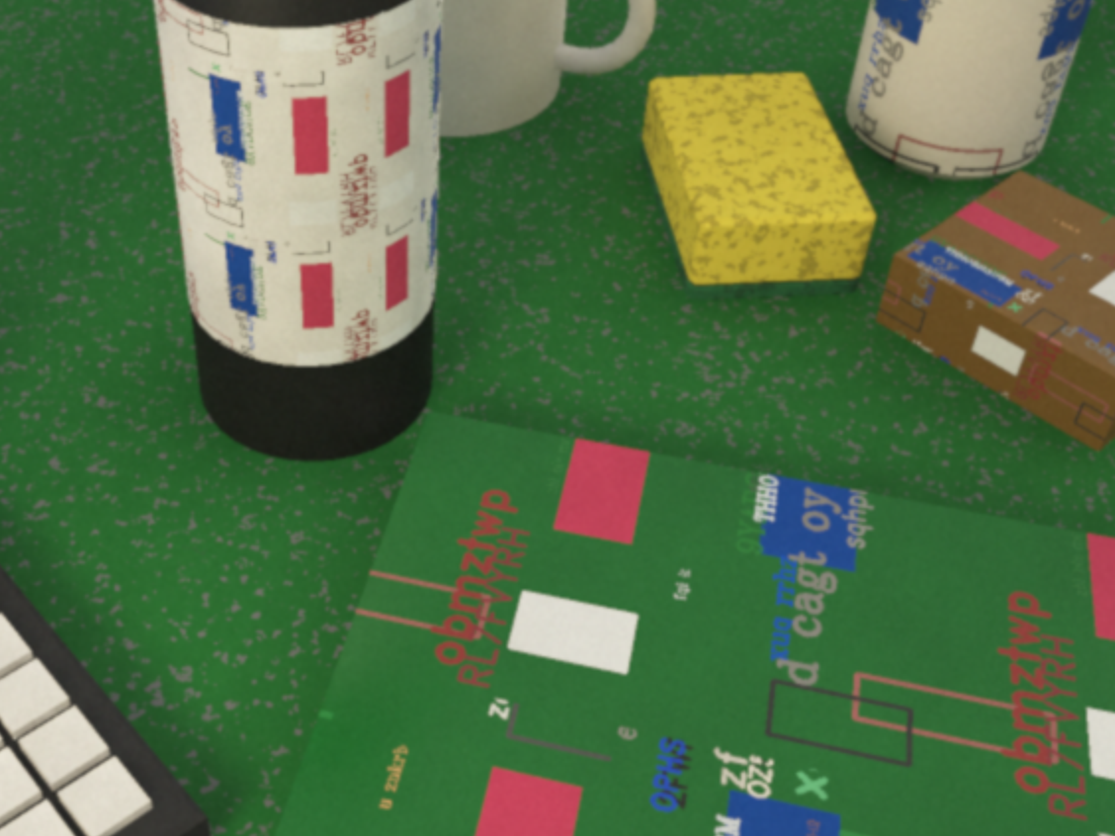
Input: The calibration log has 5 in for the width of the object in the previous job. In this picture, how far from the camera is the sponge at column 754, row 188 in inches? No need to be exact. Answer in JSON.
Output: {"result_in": 20}
